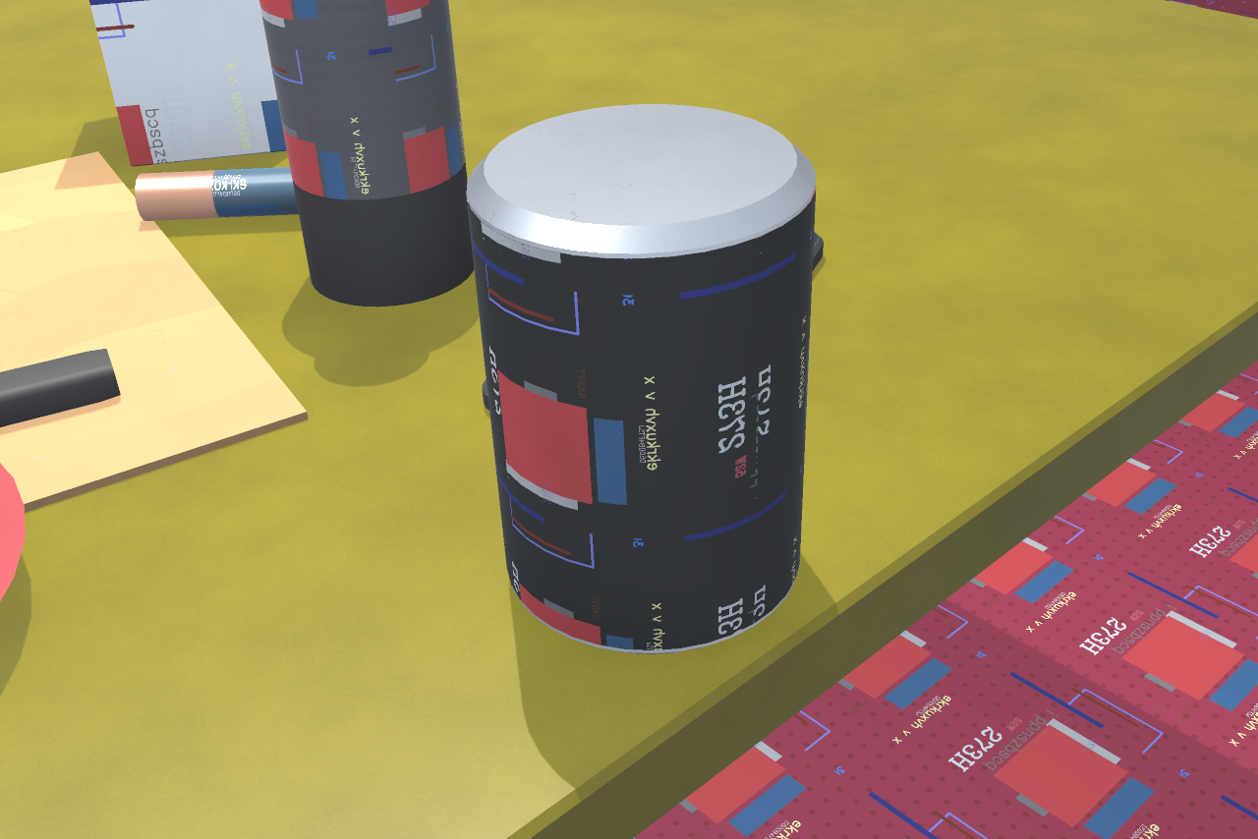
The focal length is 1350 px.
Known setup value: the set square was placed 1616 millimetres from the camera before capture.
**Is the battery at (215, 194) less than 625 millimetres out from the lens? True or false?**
True

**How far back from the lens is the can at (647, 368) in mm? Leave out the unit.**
270

